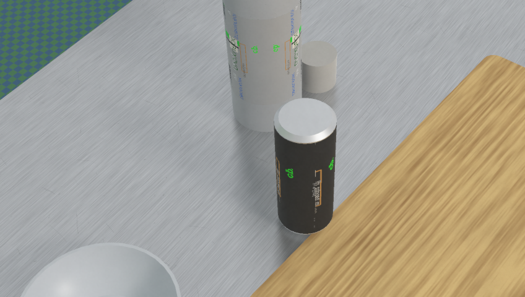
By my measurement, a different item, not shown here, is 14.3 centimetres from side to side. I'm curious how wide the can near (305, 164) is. 5.1 centimetres
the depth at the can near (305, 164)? 65 centimetres
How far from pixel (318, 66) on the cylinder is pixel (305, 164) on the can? 20.8 centimetres
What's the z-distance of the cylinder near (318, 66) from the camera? 83 centimetres
